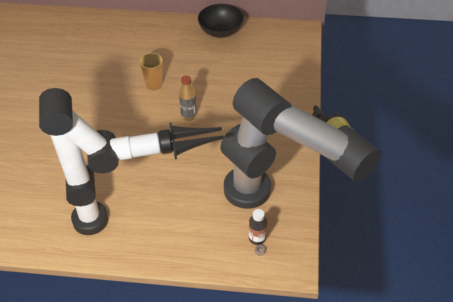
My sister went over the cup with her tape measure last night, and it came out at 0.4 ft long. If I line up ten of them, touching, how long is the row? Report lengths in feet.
That would be 4 ft.
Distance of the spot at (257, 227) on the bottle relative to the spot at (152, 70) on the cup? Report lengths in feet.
Straight line: 2.3 ft.
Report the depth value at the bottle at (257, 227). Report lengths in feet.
Depth: 5.5 ft.
